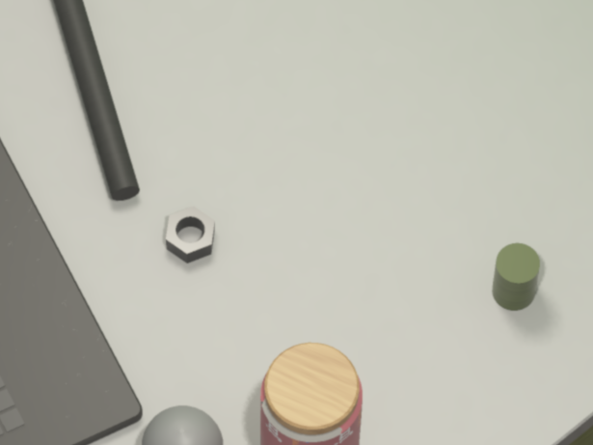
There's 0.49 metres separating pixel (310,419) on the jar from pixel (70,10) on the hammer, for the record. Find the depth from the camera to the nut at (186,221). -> 3.17 metres
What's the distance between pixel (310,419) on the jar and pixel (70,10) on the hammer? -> 0.49 metres
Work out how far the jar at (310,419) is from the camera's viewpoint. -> 2.95 metres
